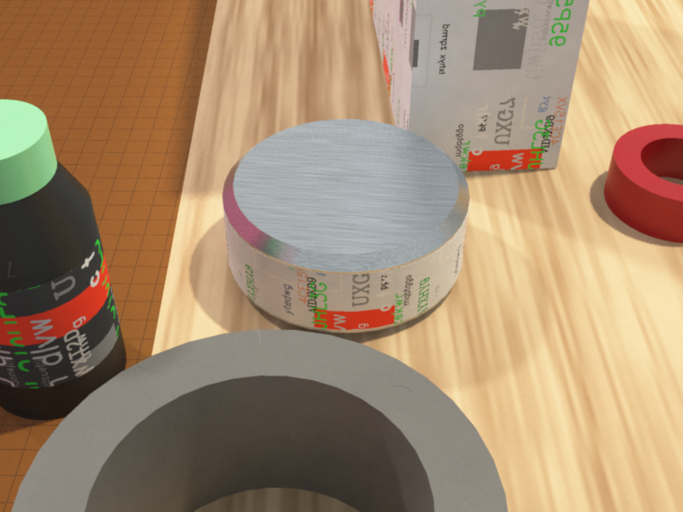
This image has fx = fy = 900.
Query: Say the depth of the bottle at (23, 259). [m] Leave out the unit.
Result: 0.233
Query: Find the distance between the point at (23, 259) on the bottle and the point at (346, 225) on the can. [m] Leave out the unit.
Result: 0.102
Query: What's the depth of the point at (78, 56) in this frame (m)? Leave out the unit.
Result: 0.443
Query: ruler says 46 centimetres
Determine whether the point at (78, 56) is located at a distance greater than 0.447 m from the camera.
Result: Yes
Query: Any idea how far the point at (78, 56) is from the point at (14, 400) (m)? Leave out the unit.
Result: 0.236
